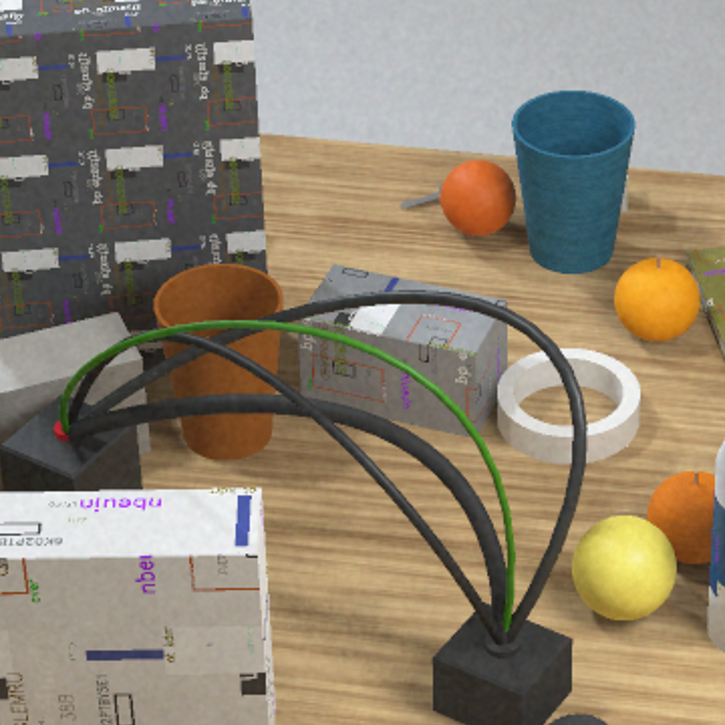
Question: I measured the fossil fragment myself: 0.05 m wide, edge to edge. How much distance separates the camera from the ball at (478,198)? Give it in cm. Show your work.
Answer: Actual span ~ 5.4 cm
Endpoints: (442, 197), (514, 197)
Span in pixels = 514 - 442 = 72 px
Focal length ~ 3040 px
Distance from the camera = focal length * actual span / span in pixels = 3040 * 5.4 / 72 = 228.0 cm
